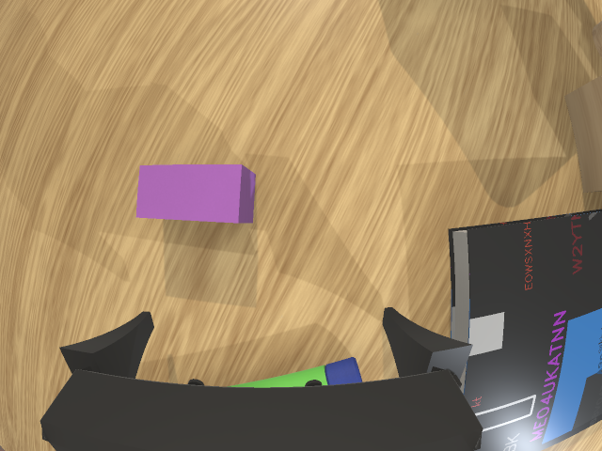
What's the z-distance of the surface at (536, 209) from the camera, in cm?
The distance from the camera to the surface at (536, 209) is 13.4 cm.

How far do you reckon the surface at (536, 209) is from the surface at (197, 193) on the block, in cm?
The direct distance between the surface at (197, 193) on the block and the surface at (536, 209) works out to 17 cm.

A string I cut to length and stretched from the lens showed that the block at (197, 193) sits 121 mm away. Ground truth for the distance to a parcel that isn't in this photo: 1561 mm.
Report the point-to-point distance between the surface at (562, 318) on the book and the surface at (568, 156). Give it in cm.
Measured point to point, the surface at (562, 318) on the book and the surface at (568, 156) are 9.1 cm apart.

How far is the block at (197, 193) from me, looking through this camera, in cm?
The camera is separated from the block at (197, 193) by 12.1 cm.

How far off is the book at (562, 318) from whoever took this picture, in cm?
Relative to the camera, the book at (562, 318) sits at a depth of 11.1 cm.

